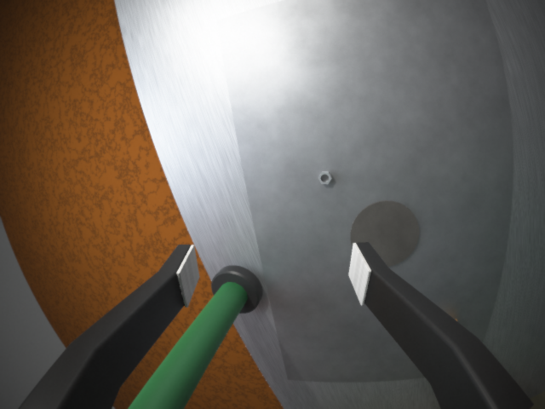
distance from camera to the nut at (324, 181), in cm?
35.5 centimeters.
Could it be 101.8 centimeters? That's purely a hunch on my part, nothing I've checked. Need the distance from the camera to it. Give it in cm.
35.5 centimeters.
